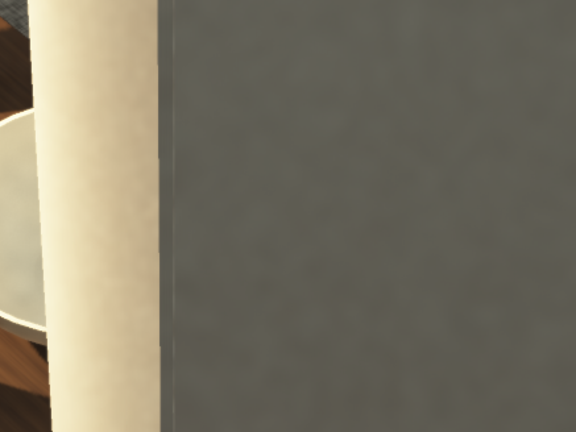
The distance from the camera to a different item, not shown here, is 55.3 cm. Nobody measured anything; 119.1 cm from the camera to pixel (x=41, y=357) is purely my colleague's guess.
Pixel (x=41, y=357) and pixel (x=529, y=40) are 75.5 cm apart.
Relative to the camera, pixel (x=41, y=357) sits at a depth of 132.1 cm.
